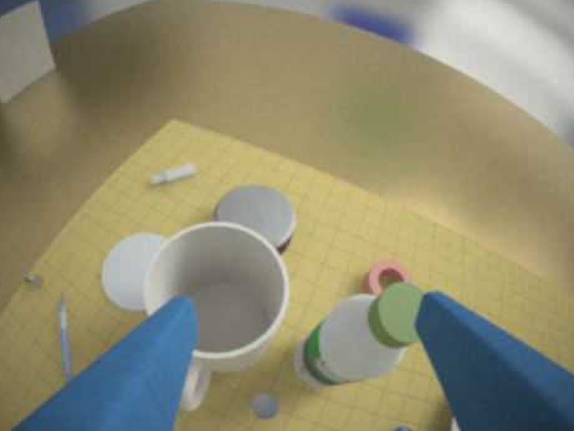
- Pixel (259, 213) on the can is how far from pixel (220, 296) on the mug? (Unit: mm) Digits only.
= 91
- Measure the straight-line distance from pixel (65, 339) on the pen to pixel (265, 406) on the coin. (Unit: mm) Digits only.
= 203
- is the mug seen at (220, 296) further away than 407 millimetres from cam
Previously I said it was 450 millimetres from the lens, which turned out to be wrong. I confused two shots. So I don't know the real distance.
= No
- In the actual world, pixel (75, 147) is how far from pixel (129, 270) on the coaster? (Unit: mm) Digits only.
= 1624
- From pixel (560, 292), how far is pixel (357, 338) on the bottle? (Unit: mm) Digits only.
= 497
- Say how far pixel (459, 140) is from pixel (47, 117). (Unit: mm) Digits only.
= 3219
